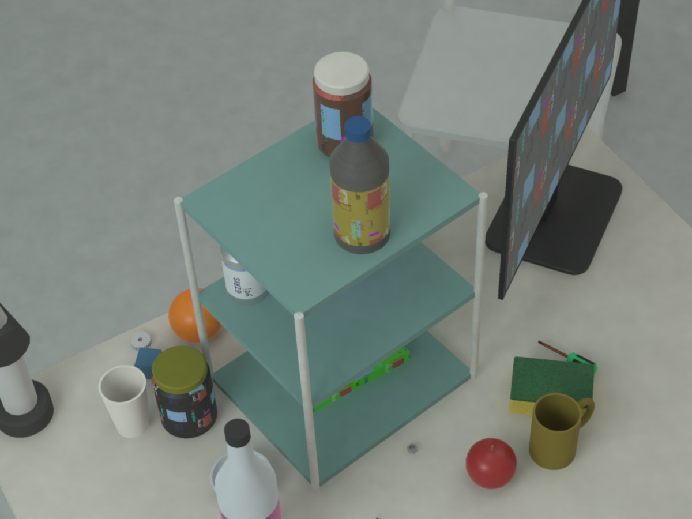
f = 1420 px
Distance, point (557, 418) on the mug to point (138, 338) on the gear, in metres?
0.6 metres

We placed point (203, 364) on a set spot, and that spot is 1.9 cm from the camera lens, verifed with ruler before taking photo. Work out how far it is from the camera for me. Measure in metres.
About 1.9 metres, going by the photo. Is 1.9 cm a typo?

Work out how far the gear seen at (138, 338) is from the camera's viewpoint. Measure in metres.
2.1 metres

